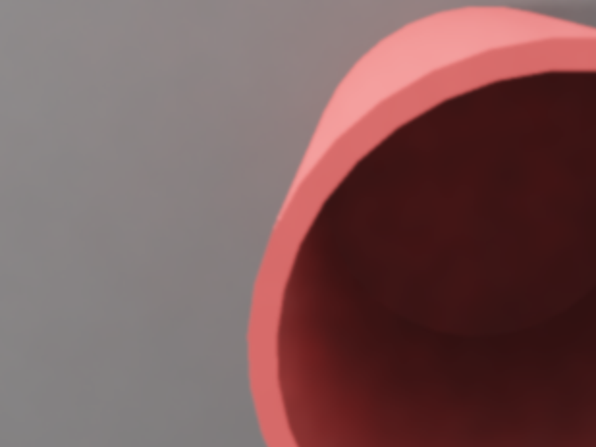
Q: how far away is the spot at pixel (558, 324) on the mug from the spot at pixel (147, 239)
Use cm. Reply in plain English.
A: They're about 8.3 centimetres apart.
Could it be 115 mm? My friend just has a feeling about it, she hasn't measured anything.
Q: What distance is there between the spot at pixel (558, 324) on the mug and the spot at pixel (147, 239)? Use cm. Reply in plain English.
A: The distance is about 8.3 centimetres.
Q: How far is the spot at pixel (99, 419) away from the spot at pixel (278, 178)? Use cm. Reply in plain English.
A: Roughly 6.6 centimetres.
